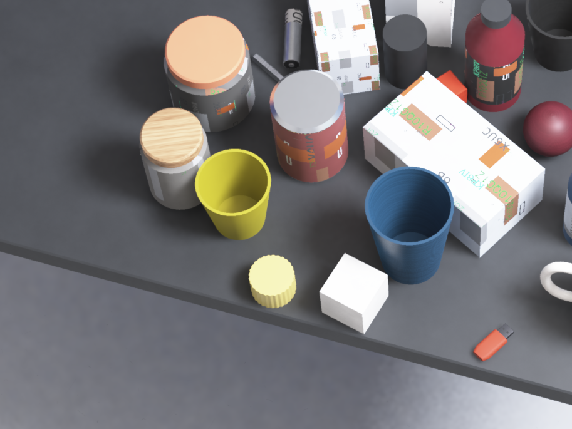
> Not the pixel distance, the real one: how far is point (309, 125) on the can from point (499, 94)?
0.22 meters
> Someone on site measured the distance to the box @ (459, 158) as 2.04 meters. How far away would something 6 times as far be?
12.24 meters
